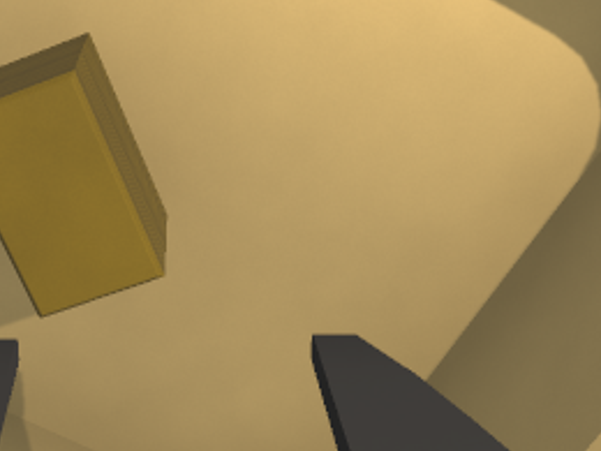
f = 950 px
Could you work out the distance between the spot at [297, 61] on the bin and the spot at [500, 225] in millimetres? 72 mm
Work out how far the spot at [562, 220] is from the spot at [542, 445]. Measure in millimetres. 62 mm
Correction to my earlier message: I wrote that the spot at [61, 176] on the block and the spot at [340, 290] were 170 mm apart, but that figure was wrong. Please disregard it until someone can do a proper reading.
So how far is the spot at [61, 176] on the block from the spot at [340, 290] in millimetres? 94 mm
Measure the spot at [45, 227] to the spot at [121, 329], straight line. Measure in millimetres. 63 mm
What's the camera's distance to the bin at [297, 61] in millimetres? 238 mm
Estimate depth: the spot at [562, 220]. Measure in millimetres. 259 mm
